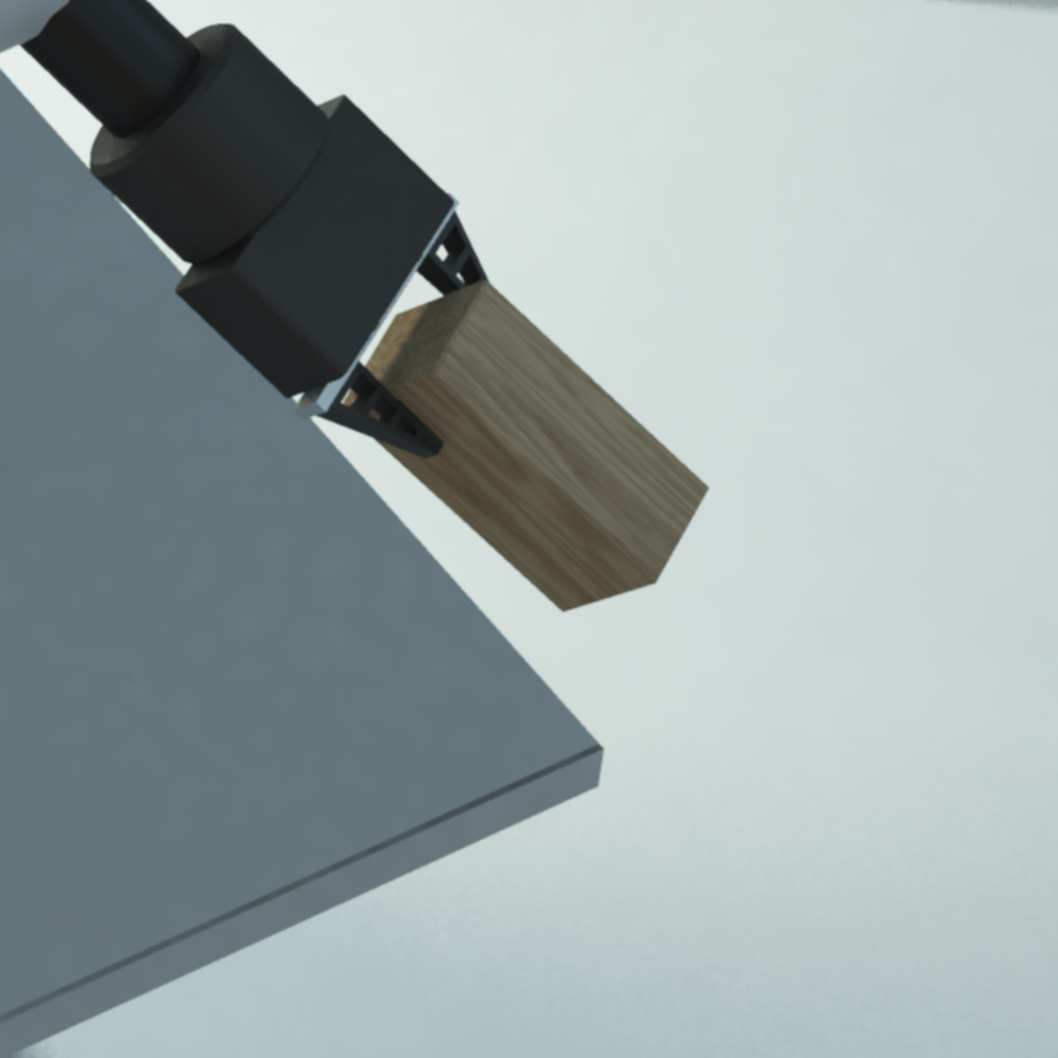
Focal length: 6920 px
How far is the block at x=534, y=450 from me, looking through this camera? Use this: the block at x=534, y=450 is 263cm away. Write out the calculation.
Depth ≈ 263.0 cm (as stated)
Answer: 263.0 cm
